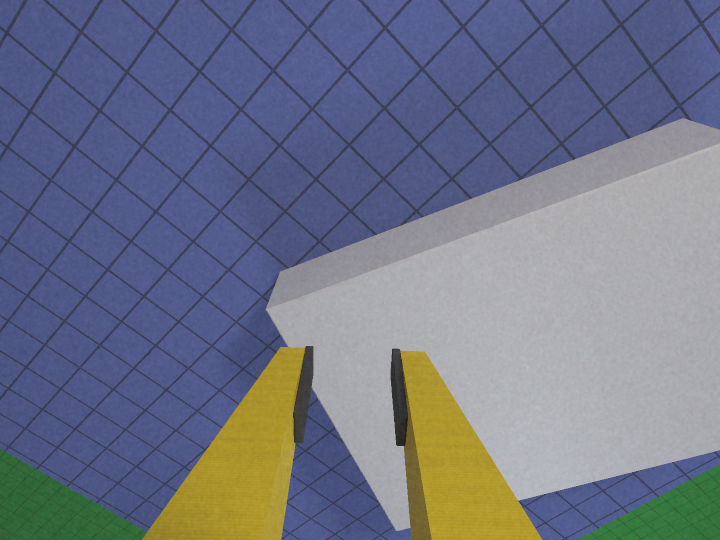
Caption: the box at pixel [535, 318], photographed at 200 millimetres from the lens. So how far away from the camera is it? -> 200 millimetres.
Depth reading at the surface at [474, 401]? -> 220 millimetres.
